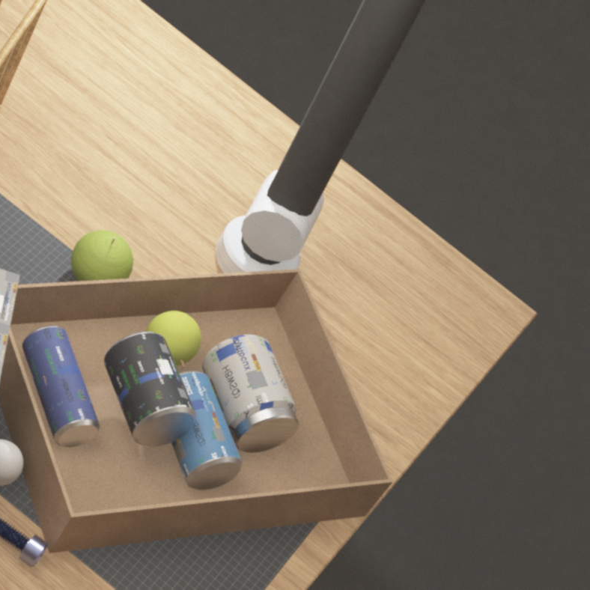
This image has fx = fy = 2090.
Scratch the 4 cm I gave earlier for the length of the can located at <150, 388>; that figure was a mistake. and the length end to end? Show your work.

Distance ≈ 230.9 cm
Edges: (128, 336), (171, 442)
Span in the image = √((171 - 128)² + (442 - 336)²) = 114 px
Real span = distance × span in the image / focal length = 230.9 × 114 / 2090 = 12.6 cm
